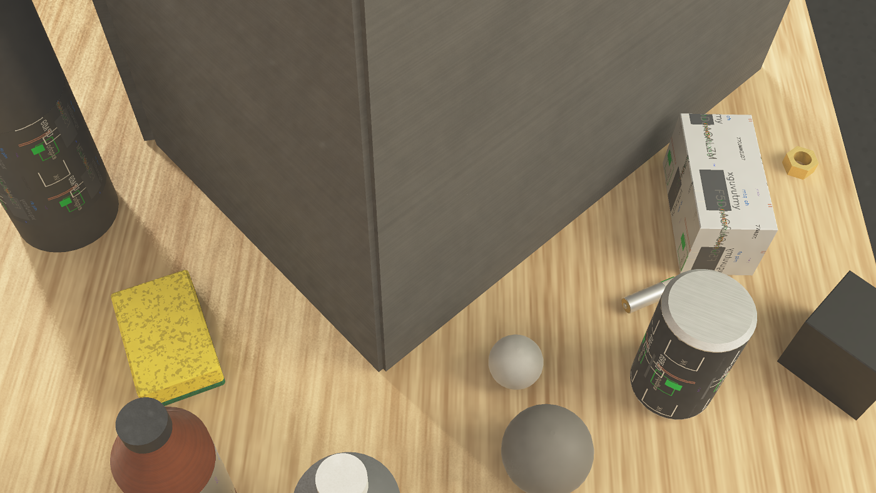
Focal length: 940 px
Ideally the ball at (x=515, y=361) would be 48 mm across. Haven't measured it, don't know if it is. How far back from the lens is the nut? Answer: Maybe 873 mm.
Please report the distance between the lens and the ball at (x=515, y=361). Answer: About 711 mm from the camera.
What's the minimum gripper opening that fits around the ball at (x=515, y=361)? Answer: 41 mm wide.
